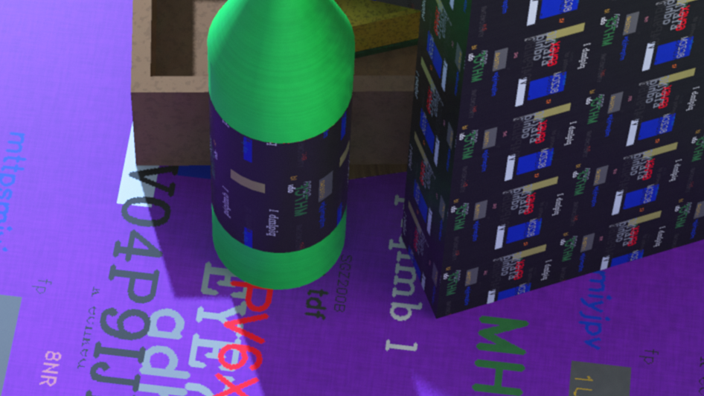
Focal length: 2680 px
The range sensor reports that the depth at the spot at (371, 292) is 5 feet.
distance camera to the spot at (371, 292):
5 feet.
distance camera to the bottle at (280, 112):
4.5 feet.
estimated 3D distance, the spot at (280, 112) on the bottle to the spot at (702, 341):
1 foot.
